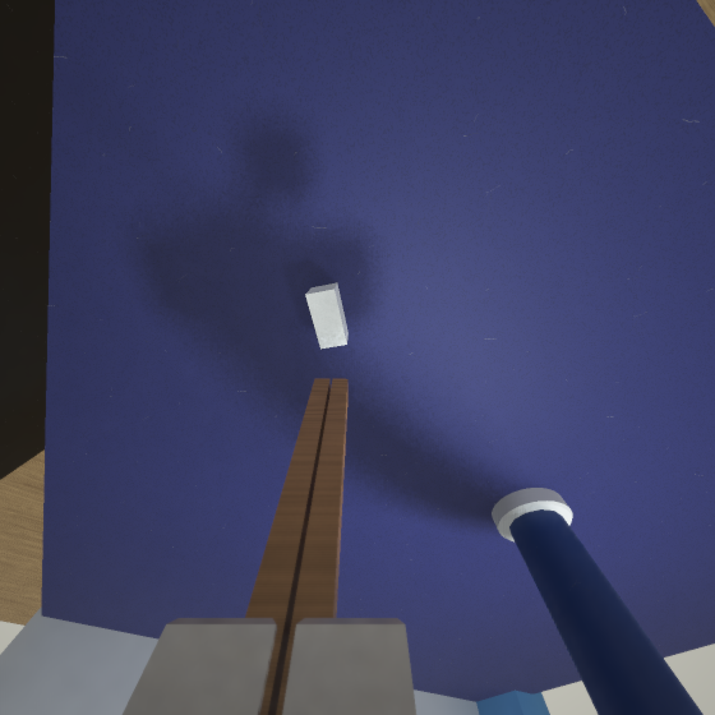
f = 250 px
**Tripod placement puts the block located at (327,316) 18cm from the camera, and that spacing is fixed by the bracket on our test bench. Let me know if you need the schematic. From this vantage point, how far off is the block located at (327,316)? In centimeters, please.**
The block located at (327,316) is at a depth of 18 cm.

